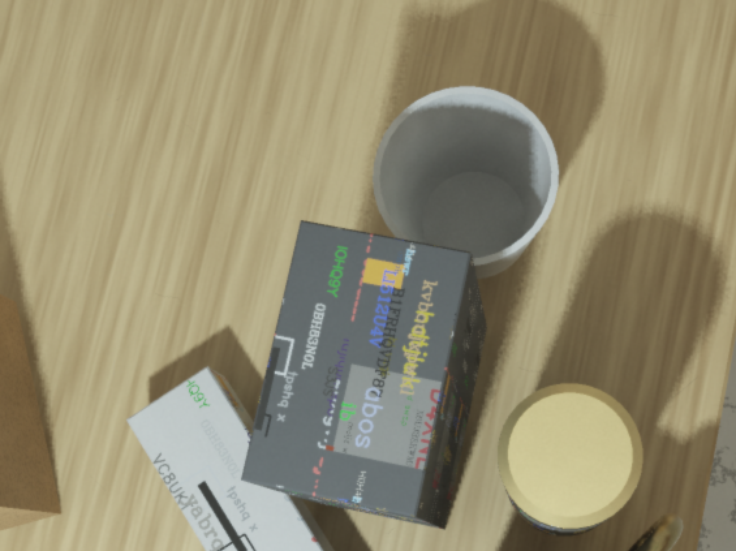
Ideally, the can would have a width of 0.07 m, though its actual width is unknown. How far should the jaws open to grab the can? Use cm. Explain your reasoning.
Depth: about 50.9 cm
Edge pixels: (507, 494), (631, 419)
Size in the image = sqrt((631 - 507)^2 + (494 - 419)^2) = 145 px
Focal length: about 1400 px
Actual size = depth * size in the image / focal length = 50.9 * 145 / 1400 = 5.3 cm
